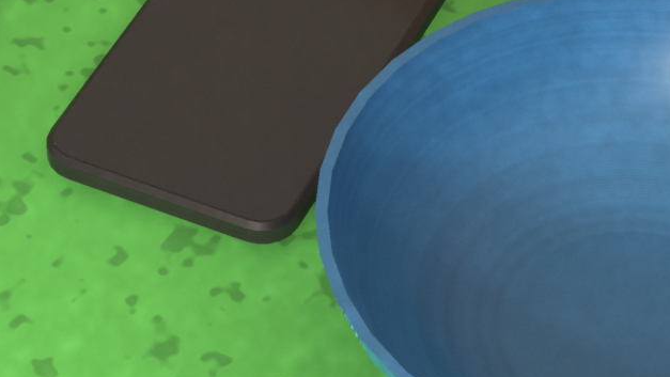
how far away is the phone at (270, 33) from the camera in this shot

89.4 centimeters

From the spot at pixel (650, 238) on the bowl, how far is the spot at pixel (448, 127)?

5.9 centimeters

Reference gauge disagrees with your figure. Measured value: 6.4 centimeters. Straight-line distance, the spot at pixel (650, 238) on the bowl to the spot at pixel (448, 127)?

6.4 centimeters

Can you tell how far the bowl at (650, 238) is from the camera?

91.2 centimeters

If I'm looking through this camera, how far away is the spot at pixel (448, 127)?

90.9 centimeters

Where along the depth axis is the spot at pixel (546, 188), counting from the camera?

91.9 centimeters

